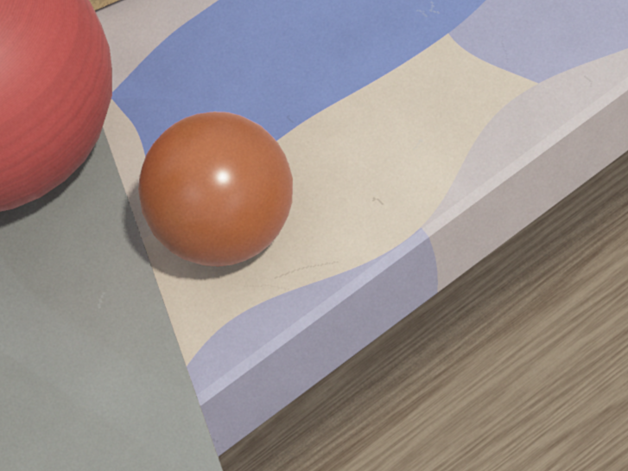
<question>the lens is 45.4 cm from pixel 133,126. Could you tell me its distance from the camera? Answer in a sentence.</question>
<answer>The camera is 45.4 cm from pixel 133,126.</answer>
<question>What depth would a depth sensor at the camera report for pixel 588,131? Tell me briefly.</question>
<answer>Depth: 42.5 cm.</answer>
